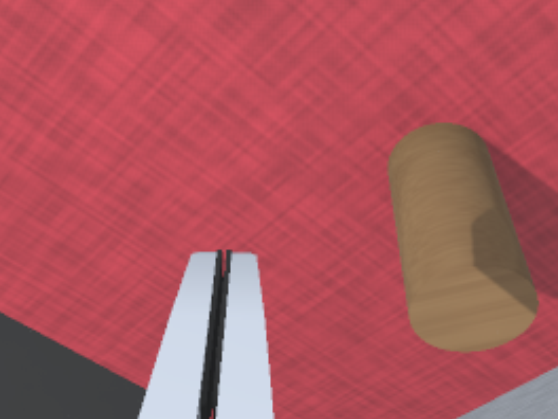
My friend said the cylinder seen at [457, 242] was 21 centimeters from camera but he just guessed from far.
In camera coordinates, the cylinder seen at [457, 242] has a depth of 25.4 centimeters.
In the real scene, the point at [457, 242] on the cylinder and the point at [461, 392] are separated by 21.2 centimeters, point to point.
